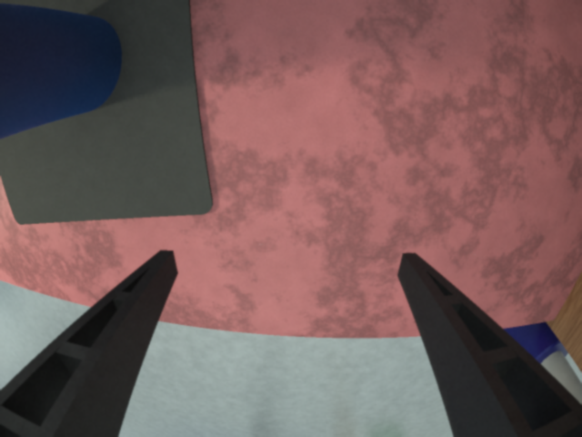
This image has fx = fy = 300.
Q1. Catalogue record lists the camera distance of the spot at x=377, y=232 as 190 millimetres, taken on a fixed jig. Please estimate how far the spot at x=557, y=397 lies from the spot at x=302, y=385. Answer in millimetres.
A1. I get 1525 millimetres.

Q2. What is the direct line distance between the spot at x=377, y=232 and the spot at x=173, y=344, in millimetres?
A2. 1328 millimetres

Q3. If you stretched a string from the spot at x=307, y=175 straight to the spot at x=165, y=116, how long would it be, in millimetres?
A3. I get 92 millimetres.

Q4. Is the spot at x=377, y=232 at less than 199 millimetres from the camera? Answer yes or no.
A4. Yes

